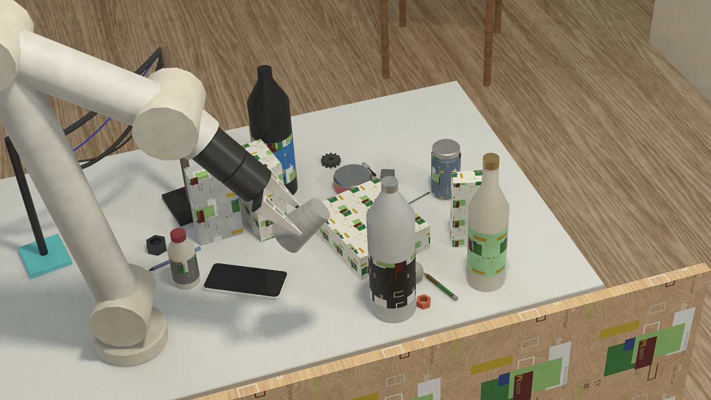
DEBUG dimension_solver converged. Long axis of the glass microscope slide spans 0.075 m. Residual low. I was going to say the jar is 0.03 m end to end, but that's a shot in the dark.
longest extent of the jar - 0.13 m
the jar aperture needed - 0.06 m
